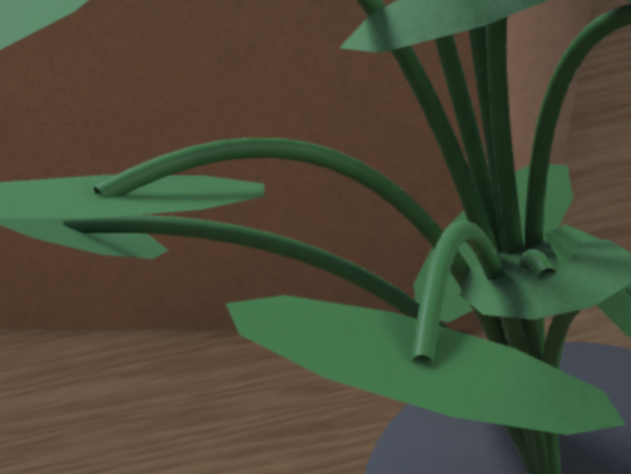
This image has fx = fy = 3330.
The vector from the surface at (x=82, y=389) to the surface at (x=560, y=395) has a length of 33.9 cm.
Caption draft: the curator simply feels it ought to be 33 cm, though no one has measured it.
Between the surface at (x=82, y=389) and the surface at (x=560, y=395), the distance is 33.9 cm.
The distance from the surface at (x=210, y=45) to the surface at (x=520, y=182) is 13.5 cm.
